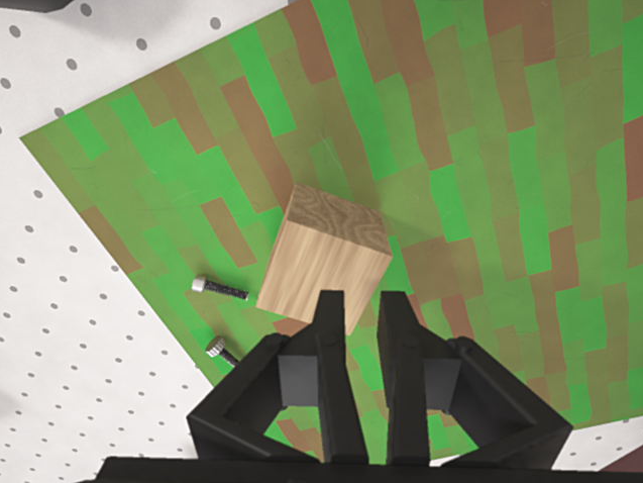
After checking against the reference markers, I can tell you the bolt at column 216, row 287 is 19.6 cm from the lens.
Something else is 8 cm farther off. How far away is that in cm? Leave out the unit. 27.6
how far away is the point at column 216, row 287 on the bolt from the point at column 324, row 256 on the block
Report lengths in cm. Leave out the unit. 8.1
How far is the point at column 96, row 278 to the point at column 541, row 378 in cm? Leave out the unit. 27.6
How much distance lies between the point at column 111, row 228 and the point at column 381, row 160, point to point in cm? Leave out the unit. 14
